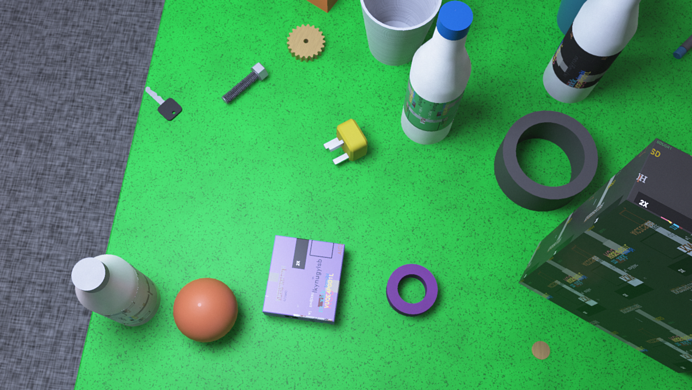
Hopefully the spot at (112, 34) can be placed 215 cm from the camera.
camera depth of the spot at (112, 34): 185 cm
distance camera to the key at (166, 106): 84 cm
